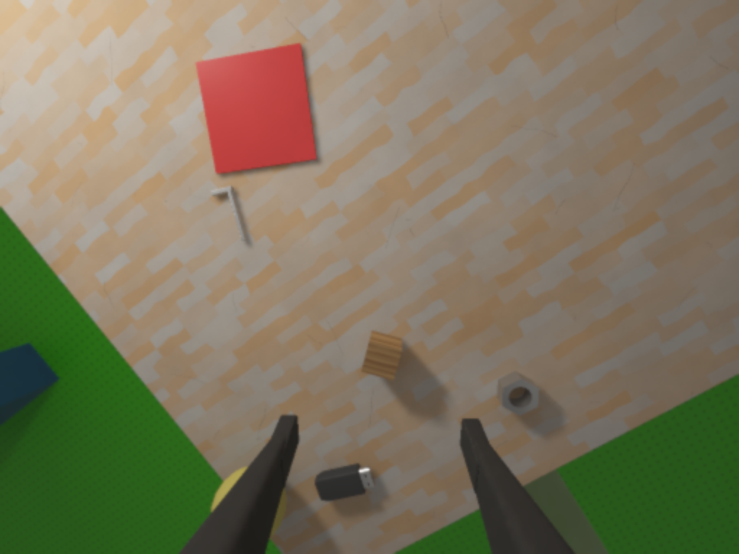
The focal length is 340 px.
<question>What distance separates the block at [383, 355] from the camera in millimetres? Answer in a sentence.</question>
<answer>The camera depth at the block at [383, 355] is 244 millimeters.</answer>
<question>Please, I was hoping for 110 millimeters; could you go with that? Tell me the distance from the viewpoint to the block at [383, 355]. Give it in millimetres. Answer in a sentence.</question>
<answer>The block at [383, 355] has a depth from the camera of 244 millimeters.</answer>
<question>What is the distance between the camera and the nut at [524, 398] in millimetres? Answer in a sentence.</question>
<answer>The range from the camera to the nut at [524, 398] is 259 millimeters.</answer>
